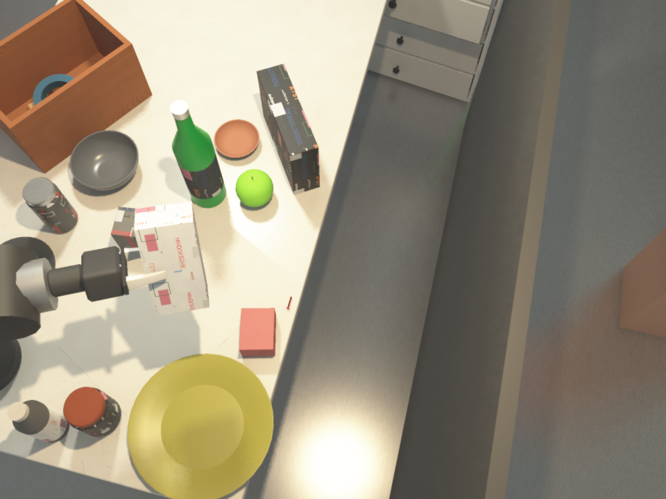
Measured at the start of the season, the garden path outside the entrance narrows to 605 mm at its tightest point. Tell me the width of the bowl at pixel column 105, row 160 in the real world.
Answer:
Roughly 140 mm
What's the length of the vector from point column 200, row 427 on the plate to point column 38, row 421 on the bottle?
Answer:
Roughly 275 mm
